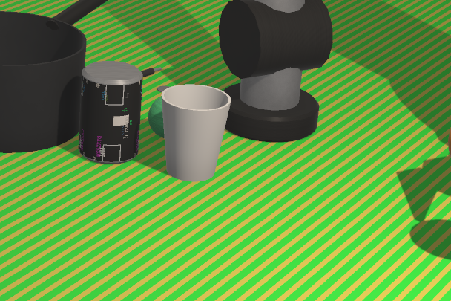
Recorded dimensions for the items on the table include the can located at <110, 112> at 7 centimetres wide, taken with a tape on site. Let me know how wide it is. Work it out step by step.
True size ≈ 7.0 cm (your figure)
No estimate is needed, so the answer is 7.0 cm.
